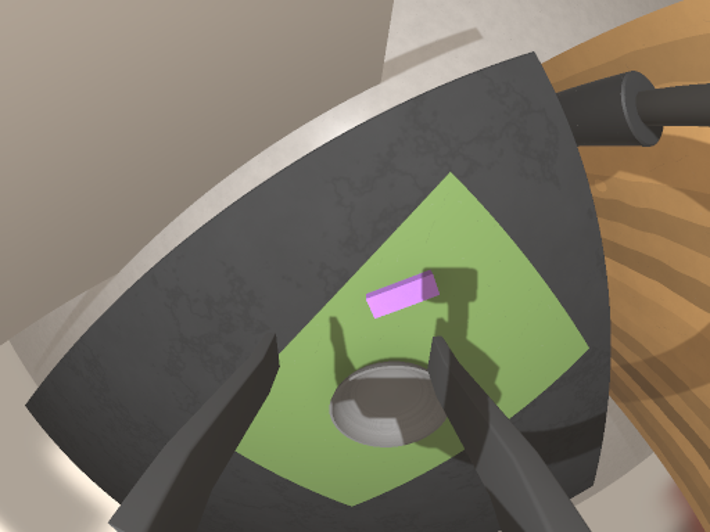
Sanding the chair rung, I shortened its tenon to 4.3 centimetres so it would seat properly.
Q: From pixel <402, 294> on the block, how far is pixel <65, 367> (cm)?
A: 66.9 centimetres
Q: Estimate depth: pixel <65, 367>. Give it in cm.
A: 36.7 centimetres
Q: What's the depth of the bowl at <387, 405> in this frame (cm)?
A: 32.1 centimetres
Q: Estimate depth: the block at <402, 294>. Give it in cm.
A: 26.6 centimetres
